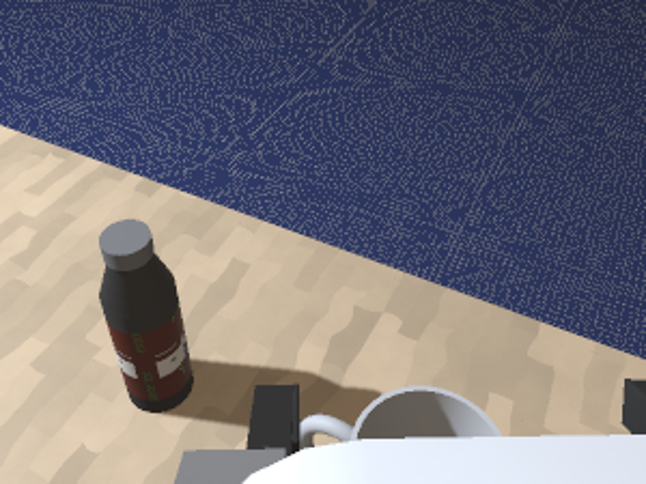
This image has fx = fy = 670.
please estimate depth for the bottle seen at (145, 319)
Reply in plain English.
That's 409 millimeters.
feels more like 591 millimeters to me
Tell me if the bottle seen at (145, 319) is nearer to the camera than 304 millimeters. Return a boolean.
false
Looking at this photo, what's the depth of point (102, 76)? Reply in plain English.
Depth: 2083 millimeters.
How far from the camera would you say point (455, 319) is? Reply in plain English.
It's roughly 542 millimeters from the lens.
